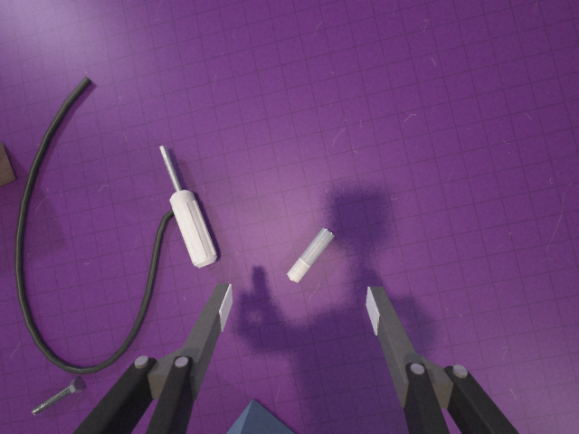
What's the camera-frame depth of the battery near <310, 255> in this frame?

22.3 cm

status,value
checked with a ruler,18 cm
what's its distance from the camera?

18 cm

